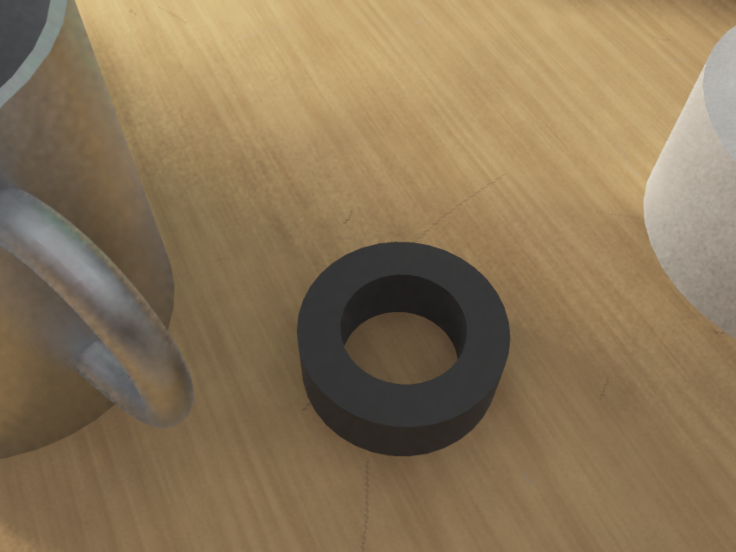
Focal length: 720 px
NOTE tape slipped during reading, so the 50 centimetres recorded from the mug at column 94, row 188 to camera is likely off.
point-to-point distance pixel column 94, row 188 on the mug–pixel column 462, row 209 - 11.8 centimetres
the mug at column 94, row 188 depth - 14.8 centimetres
